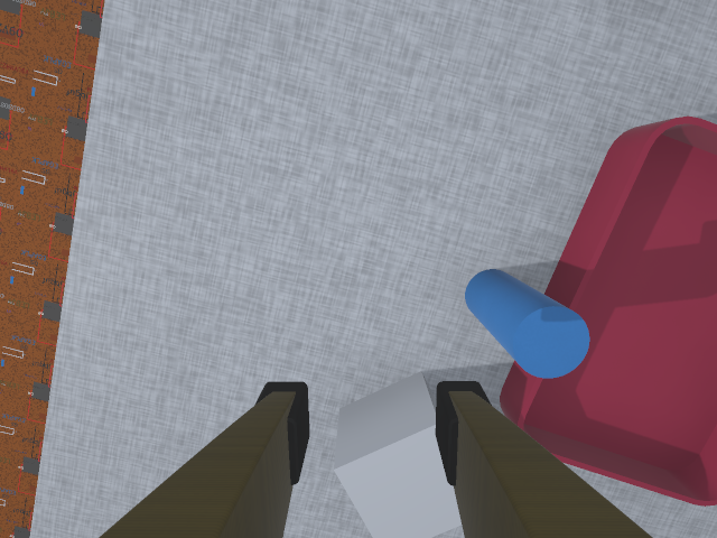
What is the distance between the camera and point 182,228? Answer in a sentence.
It's 22.3 centimeters away.
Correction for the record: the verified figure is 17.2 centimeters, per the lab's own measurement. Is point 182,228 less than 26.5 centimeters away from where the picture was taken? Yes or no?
Yes
